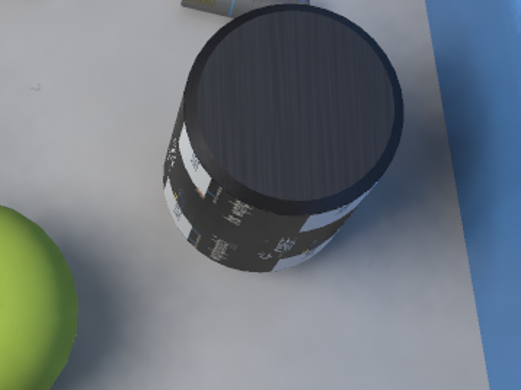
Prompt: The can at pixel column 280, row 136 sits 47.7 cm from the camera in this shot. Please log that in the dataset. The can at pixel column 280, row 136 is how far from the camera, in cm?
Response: In camera coordinates, the can at pixel column 280, row 136 has a depth of 47.7 cm.

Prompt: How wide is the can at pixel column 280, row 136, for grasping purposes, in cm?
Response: The width across the can at pixel column 280, row 136 works out to 5.9 cm.

